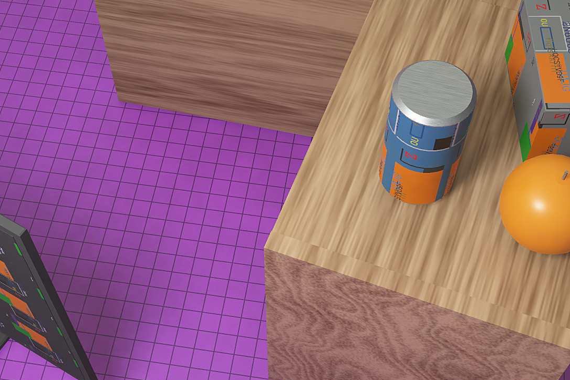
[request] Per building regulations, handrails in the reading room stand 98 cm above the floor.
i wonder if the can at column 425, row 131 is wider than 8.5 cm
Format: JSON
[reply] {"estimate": false}
